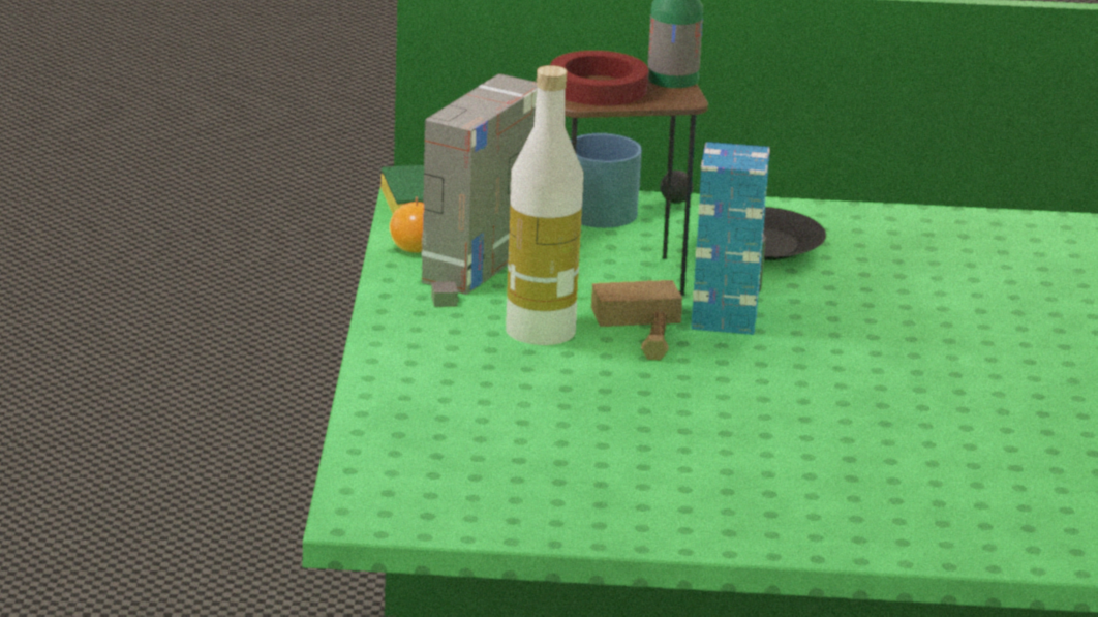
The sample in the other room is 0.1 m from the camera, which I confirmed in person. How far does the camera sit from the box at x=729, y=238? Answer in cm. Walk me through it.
True span ≈ 6.9 cm
Edge pixels: (697, 236), (761, 240)
Span in the image = √((761 − 697)² + (240 − 236)²) = 64 px
Focal length ≈ 3070 px
Distance = focal length × true span ÷ span in the image = 3070 × 6.9 ÷ 64 = 331.0 cm
